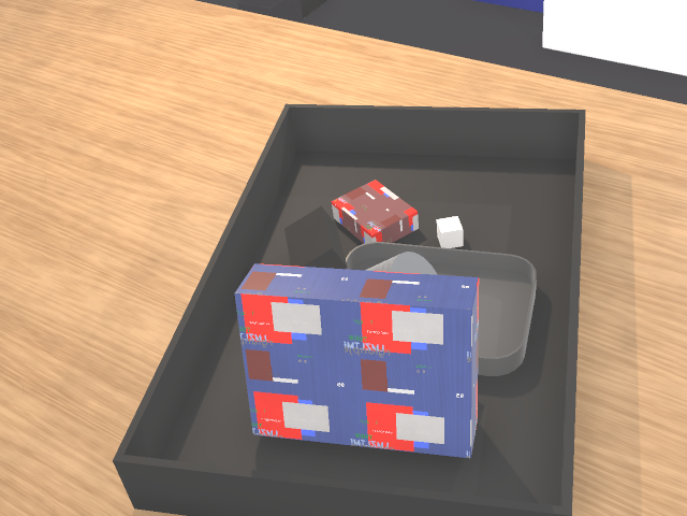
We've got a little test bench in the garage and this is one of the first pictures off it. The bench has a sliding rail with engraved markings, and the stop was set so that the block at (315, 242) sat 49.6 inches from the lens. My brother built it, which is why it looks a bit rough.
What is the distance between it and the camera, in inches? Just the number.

49.6

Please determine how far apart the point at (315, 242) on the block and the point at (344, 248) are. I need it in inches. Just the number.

3.5

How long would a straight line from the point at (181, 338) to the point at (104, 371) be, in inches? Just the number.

6.2

